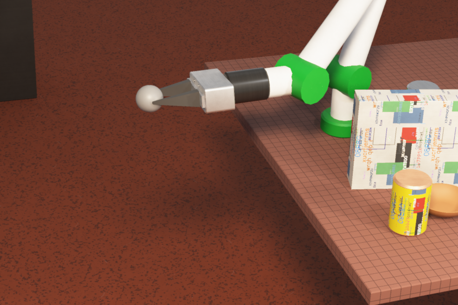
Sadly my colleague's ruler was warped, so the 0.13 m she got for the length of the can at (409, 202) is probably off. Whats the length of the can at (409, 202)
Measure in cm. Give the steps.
Distance ≈ 207.7 cm
Endpoints: (406, 235), (413, 169)
Size in the image = √((413 − 406)² + (235 − 169)²) = 66 px
Focal length ≈ 1100 px
True size = distance × size in the image / focal length = 207.7 × 66 / 1100 = 12.5 cm
